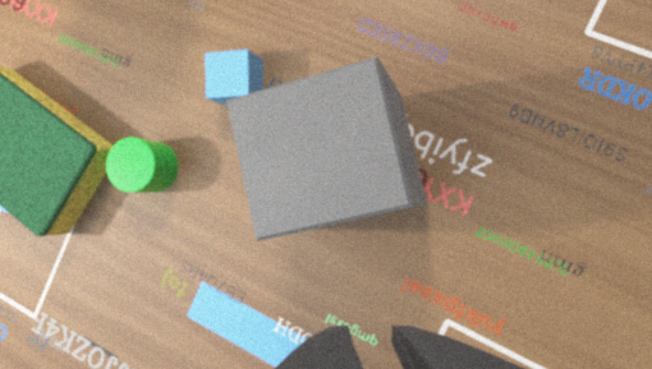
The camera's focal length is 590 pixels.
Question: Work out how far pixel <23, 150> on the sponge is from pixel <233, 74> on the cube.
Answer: The direct distance between pixel <23, 150> on the sponge and pixel <233, 74> on the cube works out to 0.134 m.

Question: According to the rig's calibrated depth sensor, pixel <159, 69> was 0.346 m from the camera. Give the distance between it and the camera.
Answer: The distance from the camera to pixel <159, 69> is 0.346 m.

